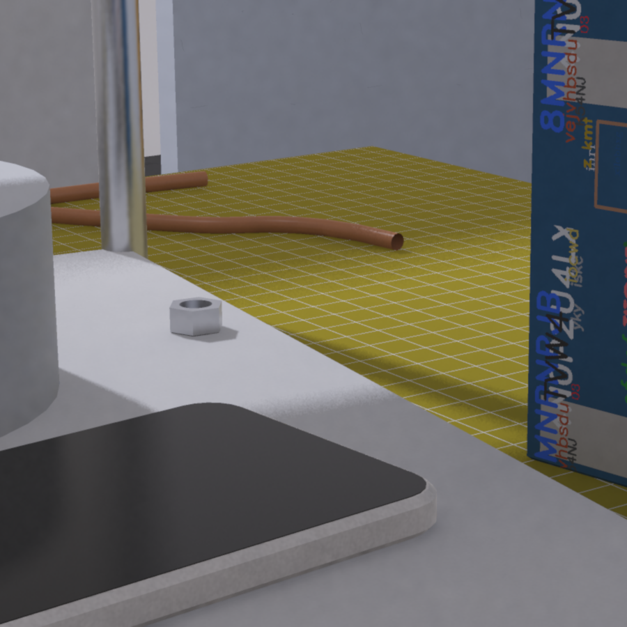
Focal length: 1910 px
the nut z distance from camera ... 19.2 inches
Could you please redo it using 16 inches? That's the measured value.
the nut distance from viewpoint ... 16 inches
